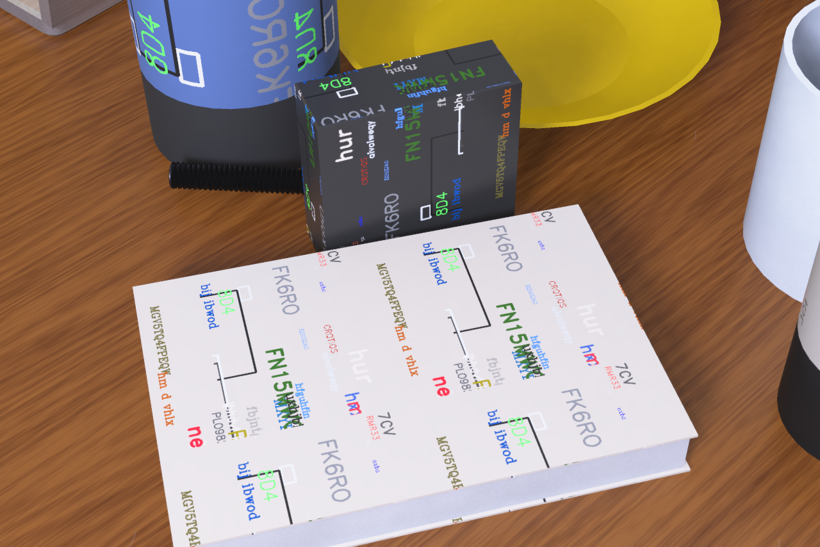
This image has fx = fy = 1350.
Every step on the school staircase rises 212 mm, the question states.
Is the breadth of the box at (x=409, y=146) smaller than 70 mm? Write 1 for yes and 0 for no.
0
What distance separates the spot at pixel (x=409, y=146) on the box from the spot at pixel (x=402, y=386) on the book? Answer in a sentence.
I'd say 94 mm.
